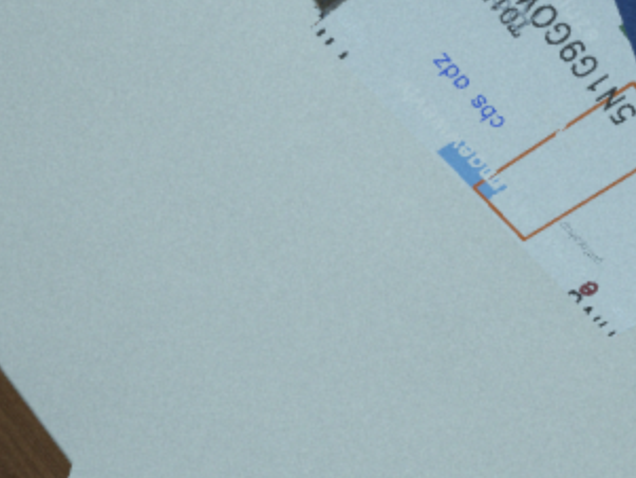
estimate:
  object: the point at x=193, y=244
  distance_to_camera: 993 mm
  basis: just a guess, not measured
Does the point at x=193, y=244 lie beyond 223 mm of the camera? Yep
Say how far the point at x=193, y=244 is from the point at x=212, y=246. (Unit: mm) 5 mm
